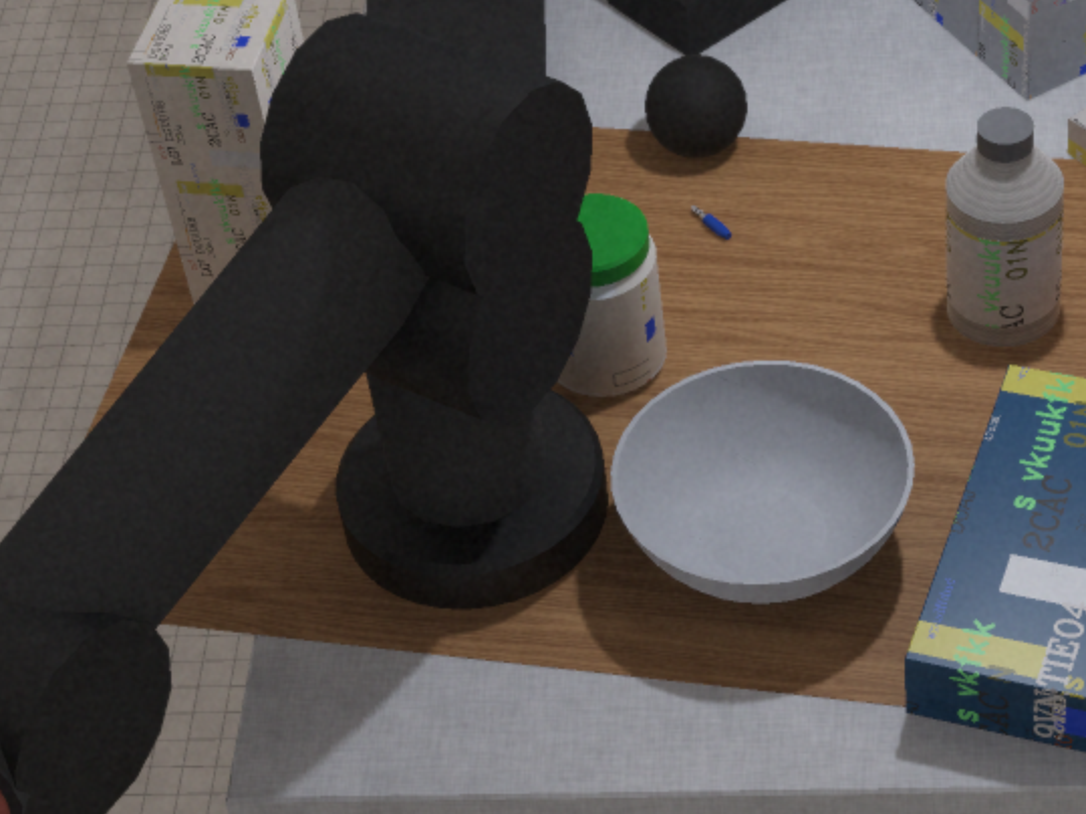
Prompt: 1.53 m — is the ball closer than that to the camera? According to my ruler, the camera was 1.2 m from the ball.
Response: Yes

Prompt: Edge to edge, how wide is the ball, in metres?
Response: 0.04

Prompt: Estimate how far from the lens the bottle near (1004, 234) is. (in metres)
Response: 1.09

